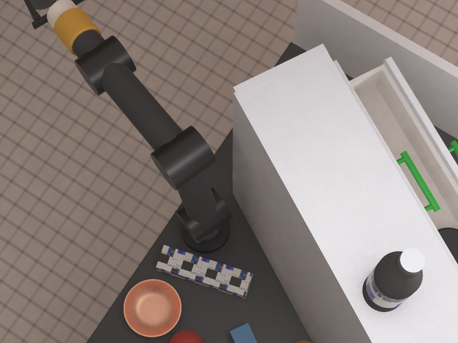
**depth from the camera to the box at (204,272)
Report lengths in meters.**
1.95m

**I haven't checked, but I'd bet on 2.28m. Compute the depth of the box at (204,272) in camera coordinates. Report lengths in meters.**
1.95m

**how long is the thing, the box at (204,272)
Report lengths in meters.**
0.19m

